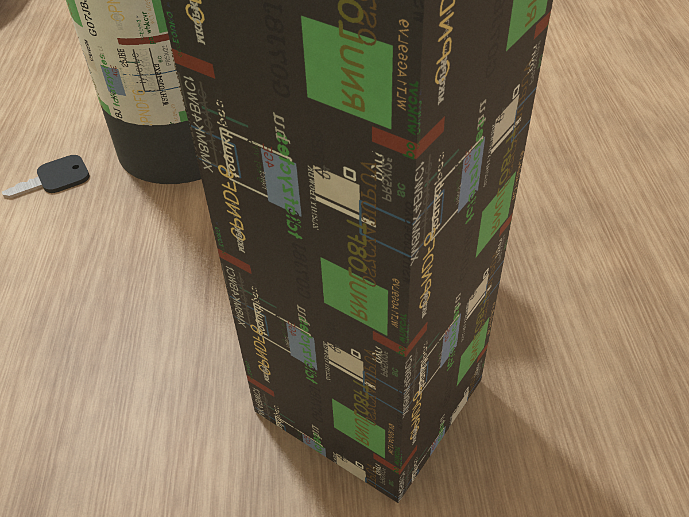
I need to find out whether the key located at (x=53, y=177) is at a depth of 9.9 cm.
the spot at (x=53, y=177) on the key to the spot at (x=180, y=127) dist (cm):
8.6
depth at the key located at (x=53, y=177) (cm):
40.3
